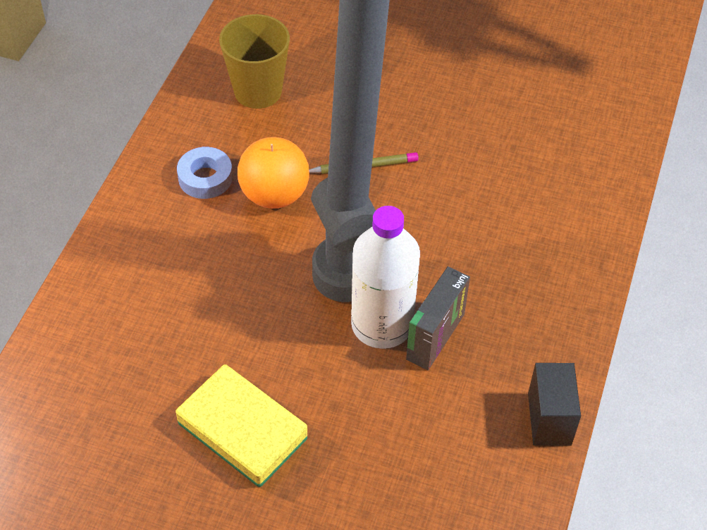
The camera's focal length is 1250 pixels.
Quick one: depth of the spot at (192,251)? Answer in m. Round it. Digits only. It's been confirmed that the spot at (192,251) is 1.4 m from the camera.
1.4
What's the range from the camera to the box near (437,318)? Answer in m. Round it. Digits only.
1.3
